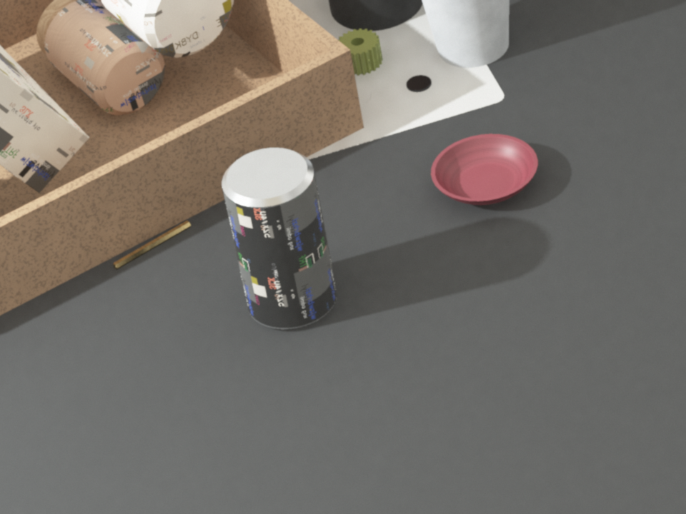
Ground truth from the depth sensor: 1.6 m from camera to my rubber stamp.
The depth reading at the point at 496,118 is 2.8 m.
